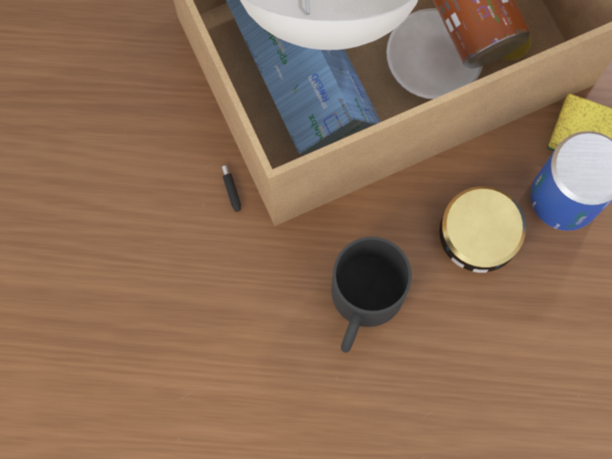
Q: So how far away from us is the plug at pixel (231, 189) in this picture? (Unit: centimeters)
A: 113.1cm
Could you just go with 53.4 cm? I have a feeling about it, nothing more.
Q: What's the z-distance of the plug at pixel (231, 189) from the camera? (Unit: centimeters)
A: 113.1cm
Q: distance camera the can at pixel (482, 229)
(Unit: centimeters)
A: 109.4cm
